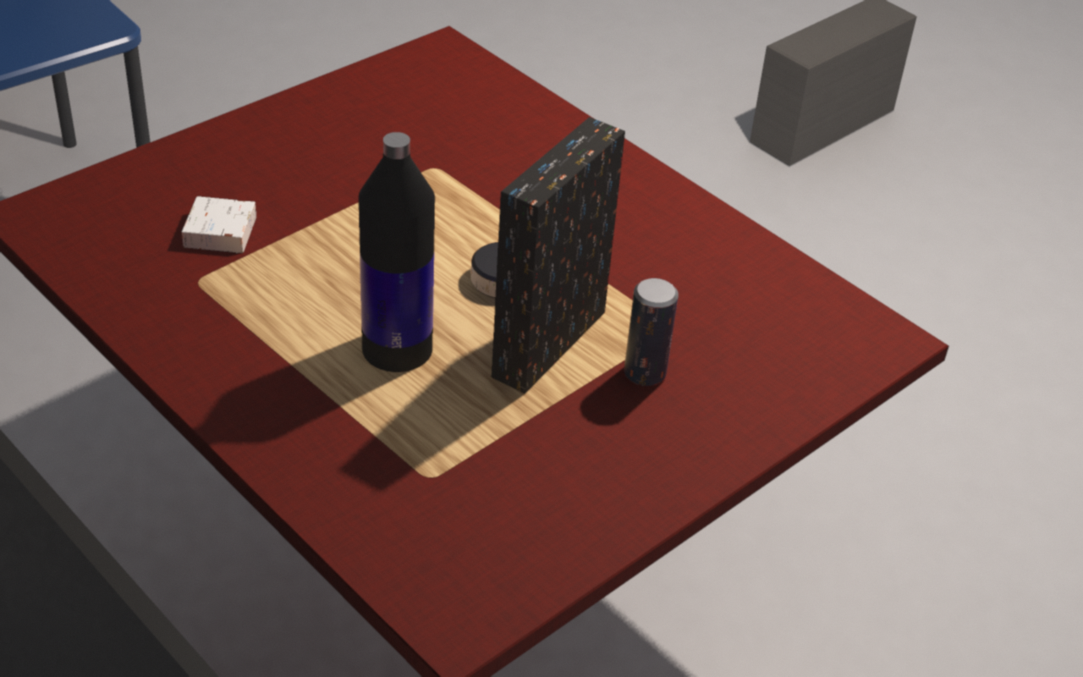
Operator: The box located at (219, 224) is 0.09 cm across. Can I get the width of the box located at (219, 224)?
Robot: It looks closer to 0.09 metres, so I'd double-check that 0.09 cm.
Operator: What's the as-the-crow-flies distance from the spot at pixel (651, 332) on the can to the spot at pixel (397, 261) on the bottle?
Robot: It comes to 0.31 metres.
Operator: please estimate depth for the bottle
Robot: Depth: 1.78 metres.
